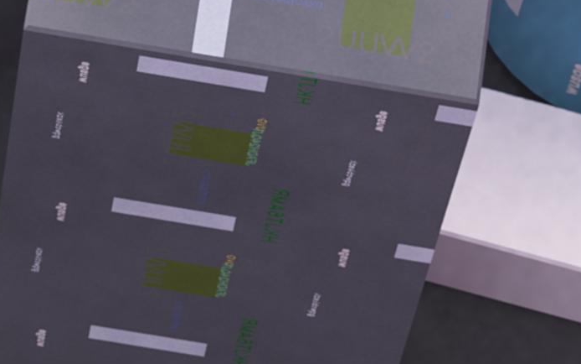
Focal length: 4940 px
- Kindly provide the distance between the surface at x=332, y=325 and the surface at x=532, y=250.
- 3.3 inches.
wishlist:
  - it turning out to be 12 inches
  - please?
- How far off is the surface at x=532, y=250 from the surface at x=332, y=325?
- 3.3 inches.
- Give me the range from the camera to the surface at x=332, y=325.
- 42.4 inches.
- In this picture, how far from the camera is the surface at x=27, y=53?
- 38.9 inches.
